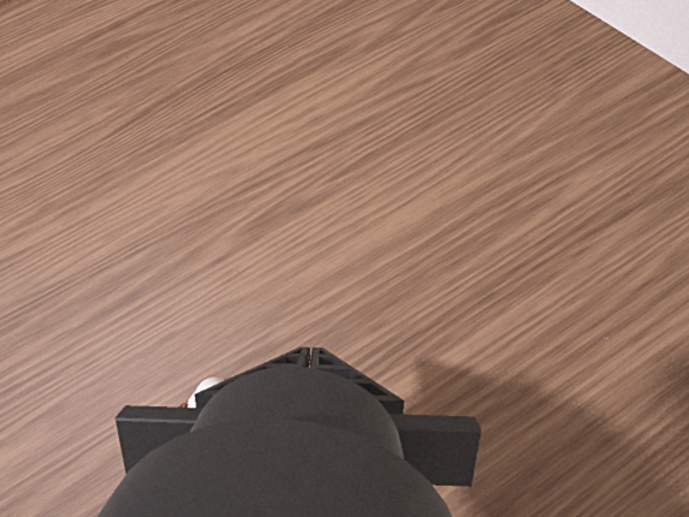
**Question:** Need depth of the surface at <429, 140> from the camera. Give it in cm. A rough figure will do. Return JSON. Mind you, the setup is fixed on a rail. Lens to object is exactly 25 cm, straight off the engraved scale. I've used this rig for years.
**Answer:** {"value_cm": 25}

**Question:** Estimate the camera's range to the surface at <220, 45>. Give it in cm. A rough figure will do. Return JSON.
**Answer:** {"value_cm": 31}

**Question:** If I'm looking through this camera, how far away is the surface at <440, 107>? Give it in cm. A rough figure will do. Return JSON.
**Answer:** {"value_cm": 26}

